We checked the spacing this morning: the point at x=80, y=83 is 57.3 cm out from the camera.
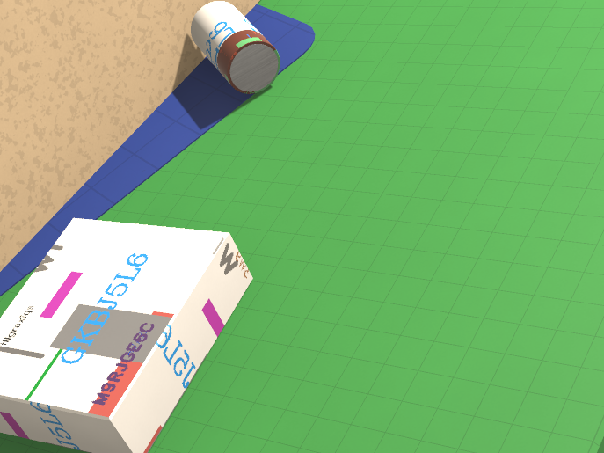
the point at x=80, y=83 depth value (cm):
57.3
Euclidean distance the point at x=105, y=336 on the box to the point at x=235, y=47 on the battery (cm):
17.1
